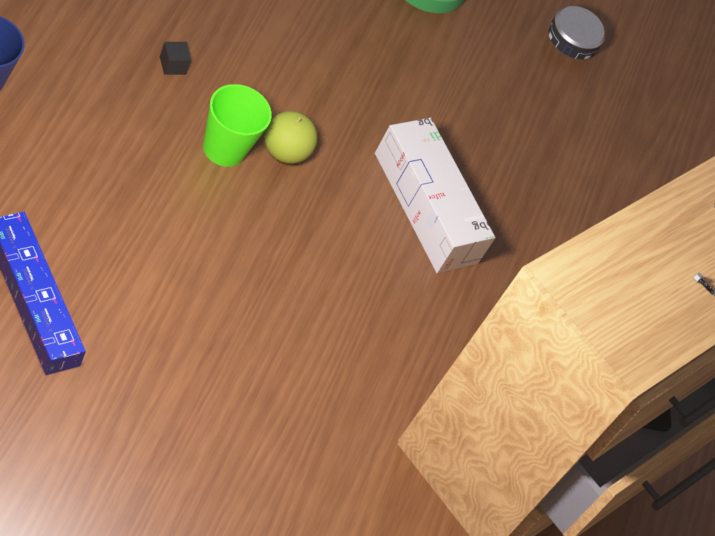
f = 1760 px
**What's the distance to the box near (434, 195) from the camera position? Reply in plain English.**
The depth is 7.8 feet.

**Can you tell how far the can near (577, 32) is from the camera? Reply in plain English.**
Roughly 8.9 feet from the viewpoint.

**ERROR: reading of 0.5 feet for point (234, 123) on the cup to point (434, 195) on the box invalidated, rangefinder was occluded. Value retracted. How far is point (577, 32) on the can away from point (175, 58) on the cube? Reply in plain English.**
Estimated: 2.1 feet.

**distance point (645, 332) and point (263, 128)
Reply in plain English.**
Close to 2.1 feet.

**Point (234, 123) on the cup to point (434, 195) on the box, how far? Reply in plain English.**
Just about 1 foot.

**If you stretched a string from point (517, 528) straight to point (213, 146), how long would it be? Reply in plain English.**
Roughly 2.2 feet.

